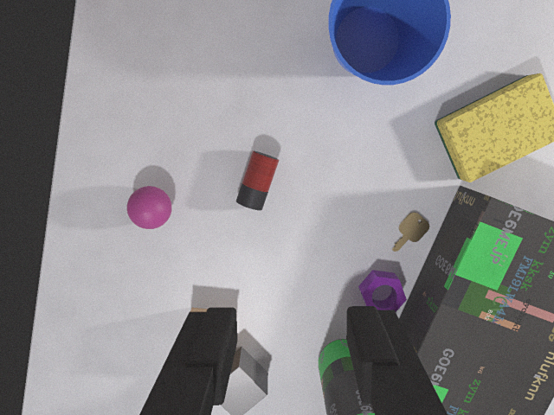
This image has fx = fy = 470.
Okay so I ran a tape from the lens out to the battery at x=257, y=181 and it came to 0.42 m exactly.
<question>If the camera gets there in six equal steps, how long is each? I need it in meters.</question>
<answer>0.07 m</answer>
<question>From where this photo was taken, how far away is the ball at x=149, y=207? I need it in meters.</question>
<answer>0.411 m</answer>
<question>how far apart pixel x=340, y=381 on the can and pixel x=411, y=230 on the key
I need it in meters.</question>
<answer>0.158 m</answer>
